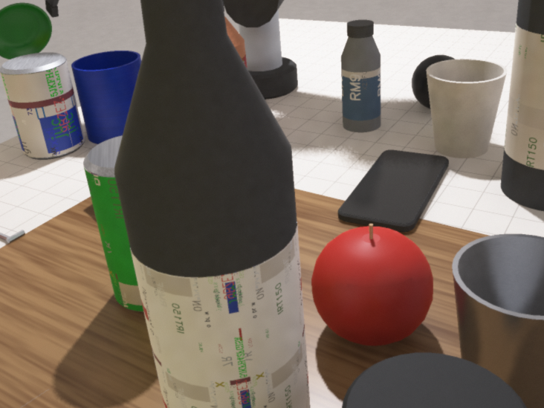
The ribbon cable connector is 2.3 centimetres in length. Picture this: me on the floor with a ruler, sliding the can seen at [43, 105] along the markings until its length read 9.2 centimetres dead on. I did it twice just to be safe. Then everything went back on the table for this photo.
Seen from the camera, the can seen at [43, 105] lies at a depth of 54.6 centimetres.
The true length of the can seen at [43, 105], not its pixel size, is 9.2 centimetres.
